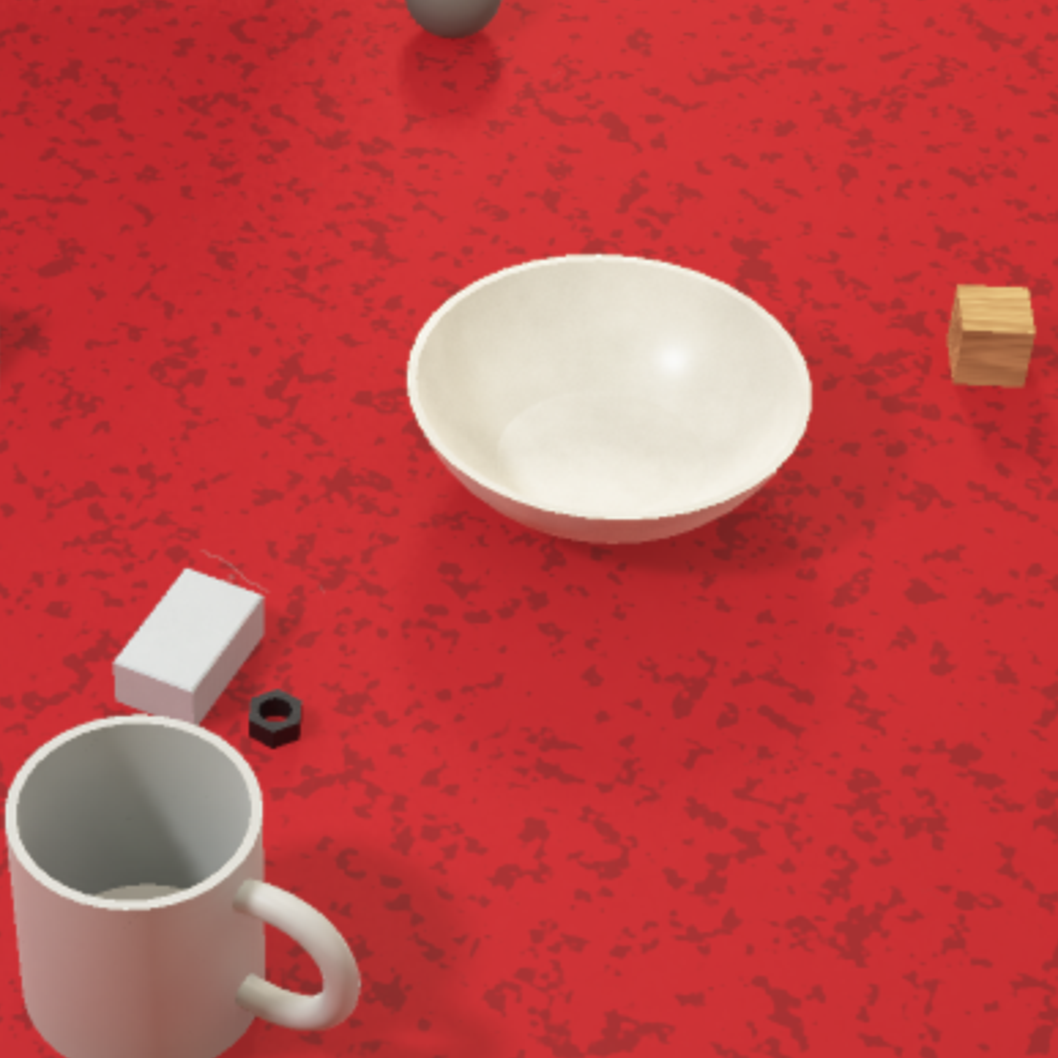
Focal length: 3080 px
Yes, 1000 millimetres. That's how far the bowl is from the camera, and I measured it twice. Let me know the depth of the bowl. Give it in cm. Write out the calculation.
Distance from the camera = 100.0 cm (from the question)
No estimate is needed, so the answer is 100.0 cm.
